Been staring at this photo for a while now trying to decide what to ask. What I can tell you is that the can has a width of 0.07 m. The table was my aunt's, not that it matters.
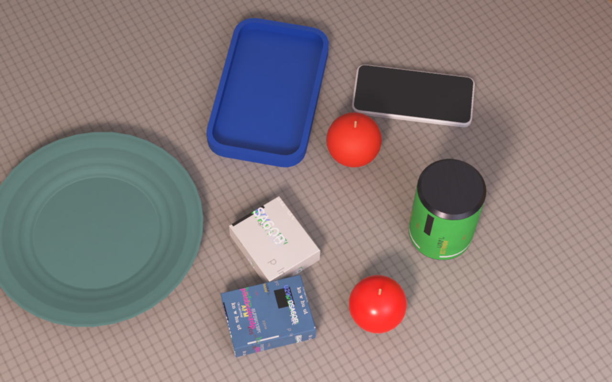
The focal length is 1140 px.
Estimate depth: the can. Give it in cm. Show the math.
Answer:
Physical size ≈ 7.0 cm (as stated)
Opposite edges: (414, 199), (478, 219)
Apparent size = √((478 - 414)² + (219 - 199)²) = 67 px
Distance from the camera = focal length · physical size / apparent size = 1140 · 7.0 / 67 = 119.1 cm
